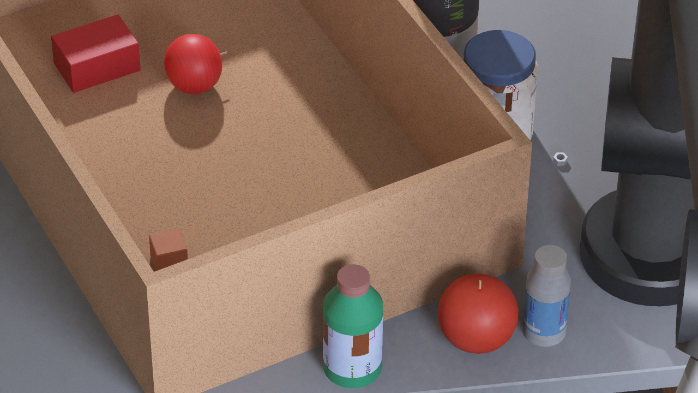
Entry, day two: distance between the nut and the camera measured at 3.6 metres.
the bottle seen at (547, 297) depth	3.3 metres
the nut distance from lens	3.6 metres
